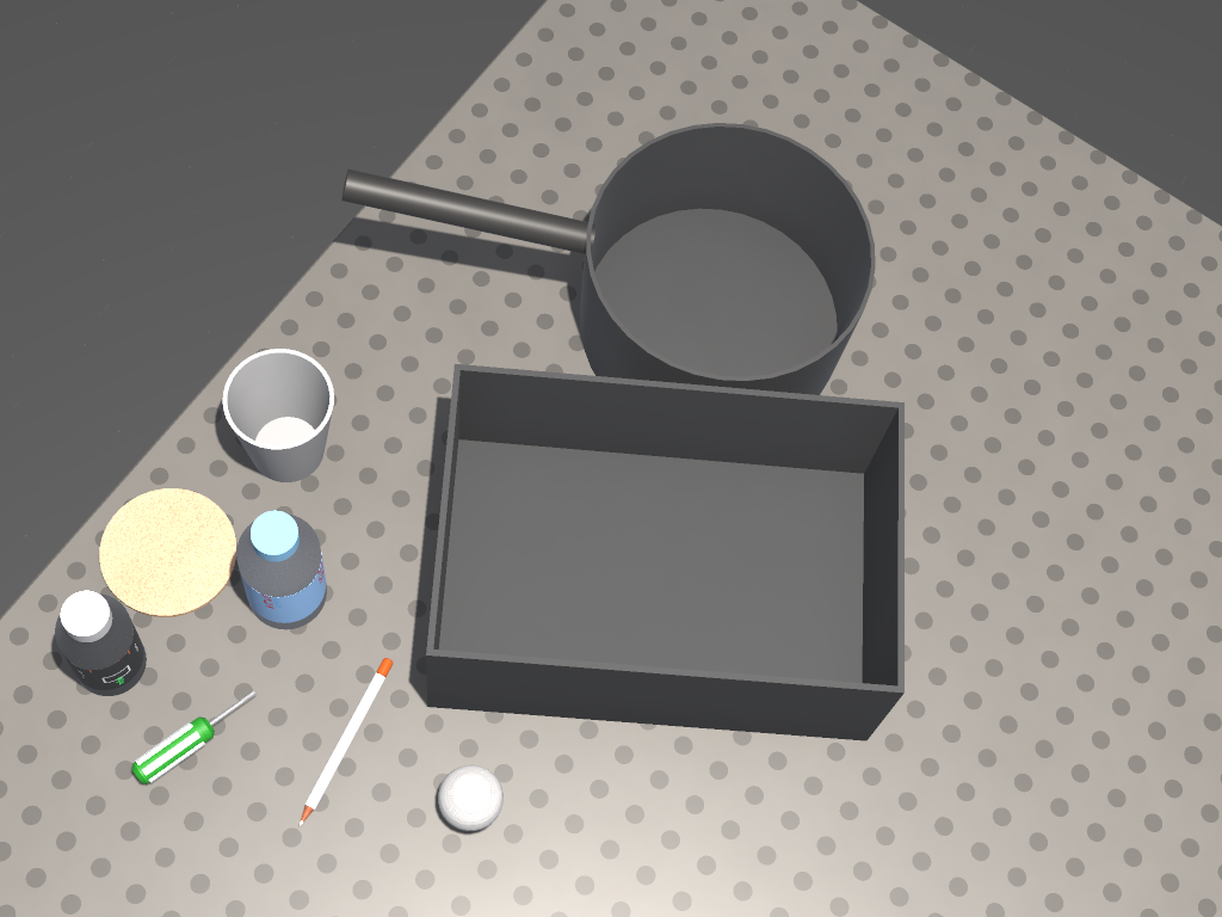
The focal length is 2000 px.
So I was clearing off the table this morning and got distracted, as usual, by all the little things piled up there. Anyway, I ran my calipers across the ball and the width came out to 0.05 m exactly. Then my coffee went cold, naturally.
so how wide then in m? The stated value is 0.05 m.
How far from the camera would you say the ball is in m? Depth: 1.55 m.
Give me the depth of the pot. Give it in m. The depth is 1.79 m.
